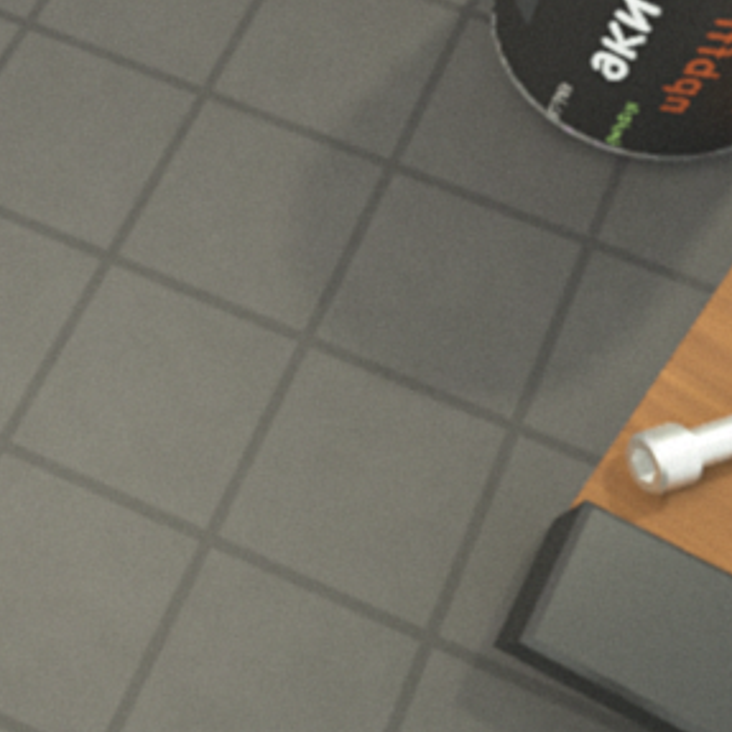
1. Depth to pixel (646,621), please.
12.1 cm
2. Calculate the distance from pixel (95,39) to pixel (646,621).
17.4 cm
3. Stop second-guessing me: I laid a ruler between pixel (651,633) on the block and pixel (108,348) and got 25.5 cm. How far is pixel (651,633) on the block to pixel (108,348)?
25.5 cm
